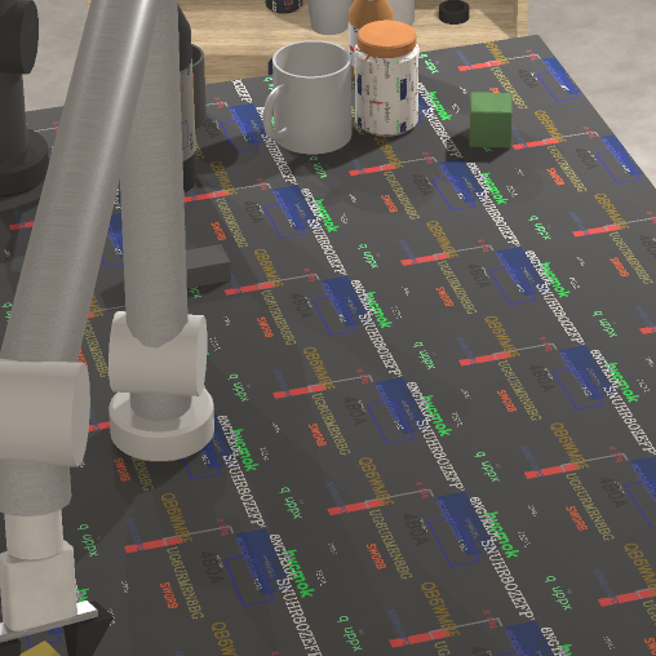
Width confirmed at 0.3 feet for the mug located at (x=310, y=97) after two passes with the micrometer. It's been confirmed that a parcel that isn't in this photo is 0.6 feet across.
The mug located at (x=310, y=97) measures 0.3 feet across.
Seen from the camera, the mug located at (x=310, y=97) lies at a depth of 9.6 feet.
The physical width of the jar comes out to 0.2 feet.
